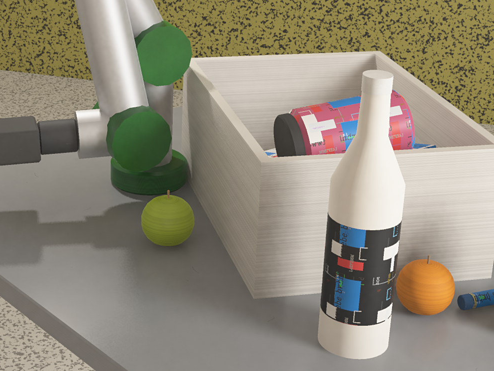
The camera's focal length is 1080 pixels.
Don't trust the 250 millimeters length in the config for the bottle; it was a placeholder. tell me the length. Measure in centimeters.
30.6
